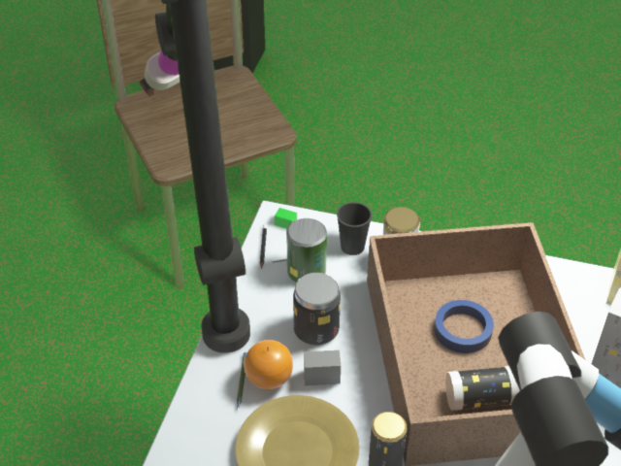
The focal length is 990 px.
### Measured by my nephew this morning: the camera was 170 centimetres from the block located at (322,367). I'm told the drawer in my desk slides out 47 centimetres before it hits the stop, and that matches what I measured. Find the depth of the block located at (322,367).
170 centimetres

